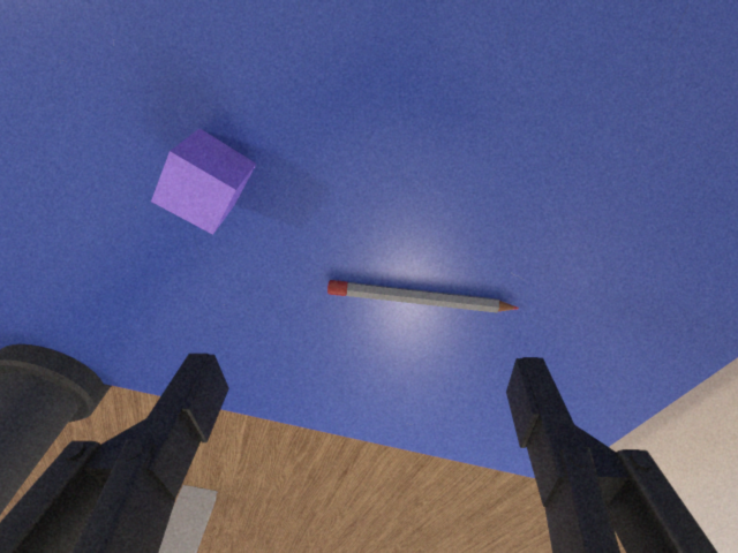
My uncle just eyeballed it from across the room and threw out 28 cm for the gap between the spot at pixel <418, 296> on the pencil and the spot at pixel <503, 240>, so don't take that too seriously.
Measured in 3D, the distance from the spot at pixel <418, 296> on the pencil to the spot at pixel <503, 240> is 7 cm.
